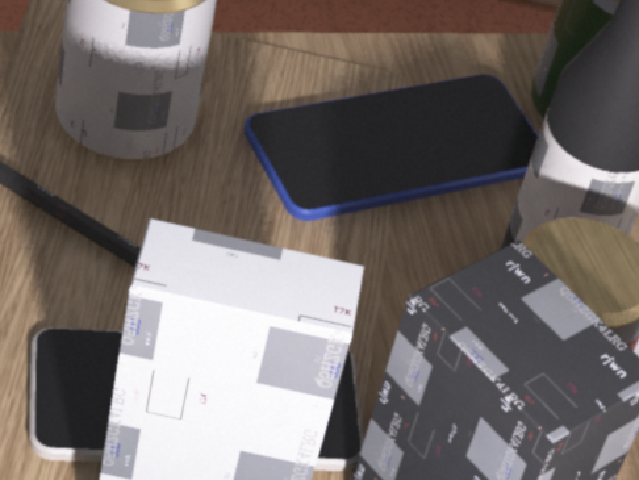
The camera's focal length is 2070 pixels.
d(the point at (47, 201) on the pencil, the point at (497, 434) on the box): 31.1 cm.
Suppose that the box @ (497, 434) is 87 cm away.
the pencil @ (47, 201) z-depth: 108.5 cm.
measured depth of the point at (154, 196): 111.5 cm.
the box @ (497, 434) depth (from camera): 87 cm.
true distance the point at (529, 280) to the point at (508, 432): 7.4 cm.
